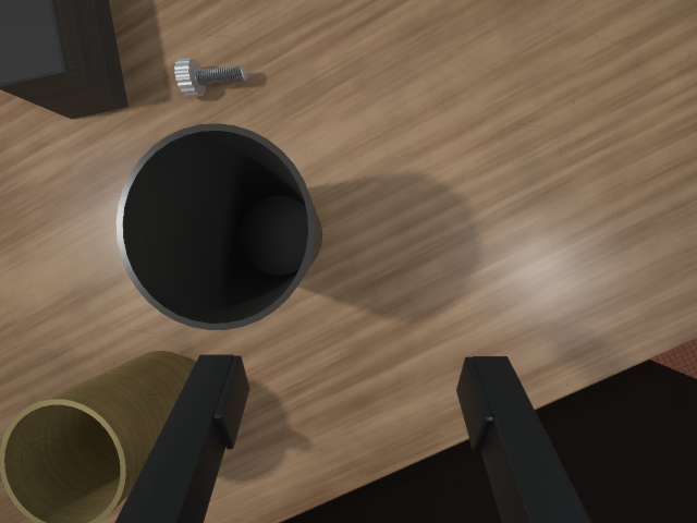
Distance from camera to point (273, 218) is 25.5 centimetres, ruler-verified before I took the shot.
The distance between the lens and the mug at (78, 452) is 22.9 centimetres.
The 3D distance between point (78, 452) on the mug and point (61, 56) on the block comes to 24.5 centimetres.
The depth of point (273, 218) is 25.5 centimetres.
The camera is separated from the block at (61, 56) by 21 centimetres.
